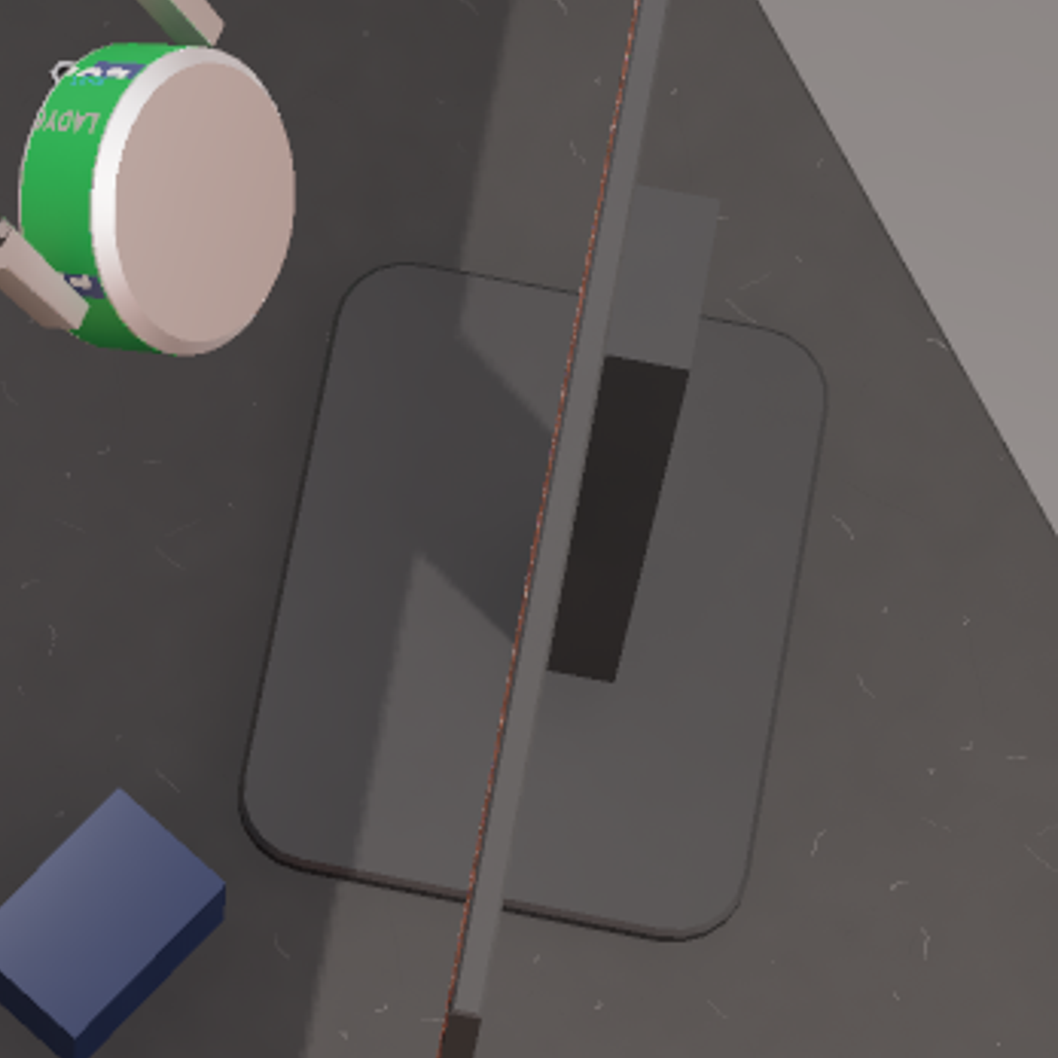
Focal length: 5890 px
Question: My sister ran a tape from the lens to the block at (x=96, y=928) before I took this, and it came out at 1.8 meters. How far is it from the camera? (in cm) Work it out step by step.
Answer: Distance ~ 180.0 cm, as given
Answer: 180.0 cm
